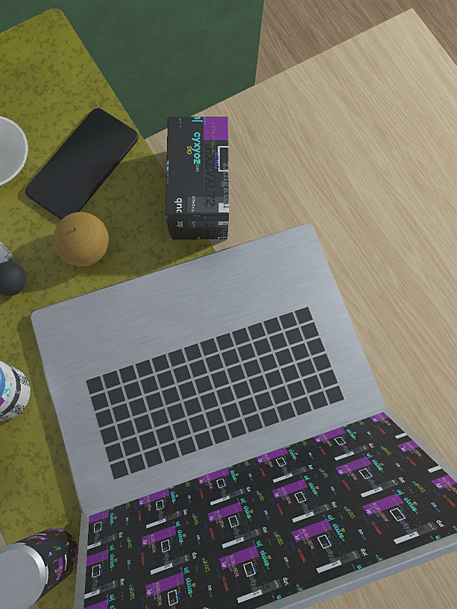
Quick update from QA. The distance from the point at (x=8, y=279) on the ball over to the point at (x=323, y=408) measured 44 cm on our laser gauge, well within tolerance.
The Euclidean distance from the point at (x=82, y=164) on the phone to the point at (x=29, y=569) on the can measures 53 cm.
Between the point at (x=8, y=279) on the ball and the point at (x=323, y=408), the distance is 44 cm.
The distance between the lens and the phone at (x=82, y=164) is 86 cm.
